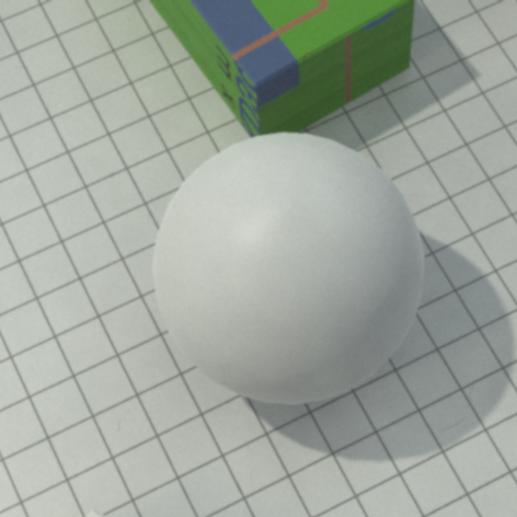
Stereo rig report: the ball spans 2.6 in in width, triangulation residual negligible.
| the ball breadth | 2.6 in |
